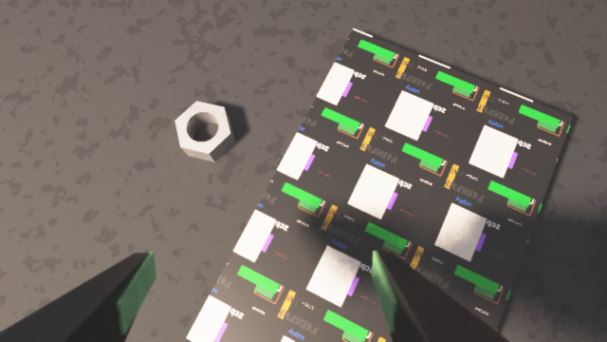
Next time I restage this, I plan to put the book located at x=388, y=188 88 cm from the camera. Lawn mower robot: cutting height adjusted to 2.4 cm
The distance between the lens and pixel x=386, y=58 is 29 cm.
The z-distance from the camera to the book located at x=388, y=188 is 26.5 cm.
